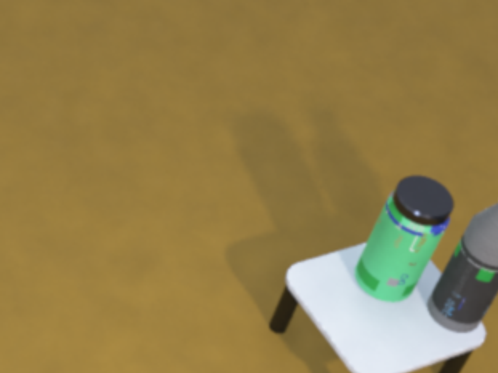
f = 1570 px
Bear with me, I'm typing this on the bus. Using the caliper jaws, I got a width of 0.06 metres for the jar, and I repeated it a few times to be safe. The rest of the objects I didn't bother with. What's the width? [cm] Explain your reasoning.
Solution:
Actual span ~ 6.0 cm (as stated)
Answer: 6.0 cm
